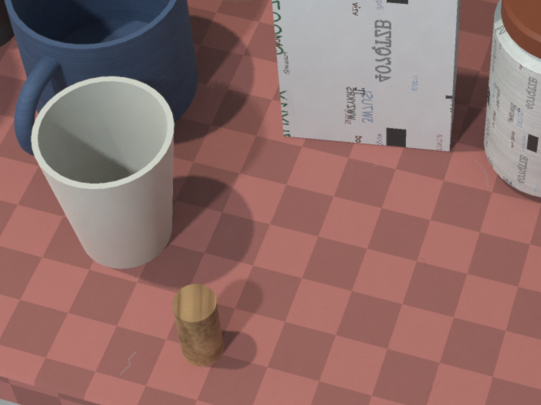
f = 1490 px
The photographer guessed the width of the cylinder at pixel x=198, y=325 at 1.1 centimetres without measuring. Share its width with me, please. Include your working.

Distance from the camera ≈ 68.7 cm
Edges: (177, 329), (219, 321)
Apparent size = √((219 - 177)² + (329 - 321)²) = 43 px
Real size = distance from the camera · apparent size / focal length = 68.7 · 43 / 1490 = 2.0 cm
